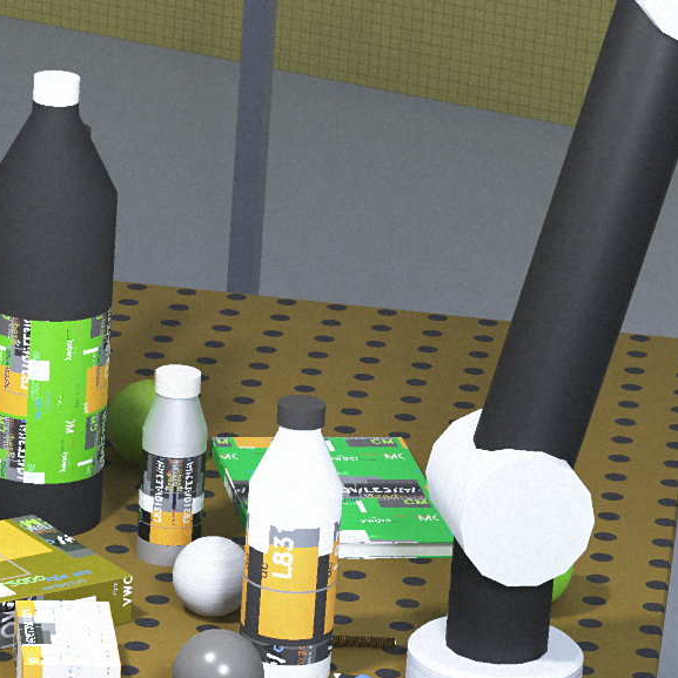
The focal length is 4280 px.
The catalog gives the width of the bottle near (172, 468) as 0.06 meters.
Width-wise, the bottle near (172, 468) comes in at 0.06 meters.
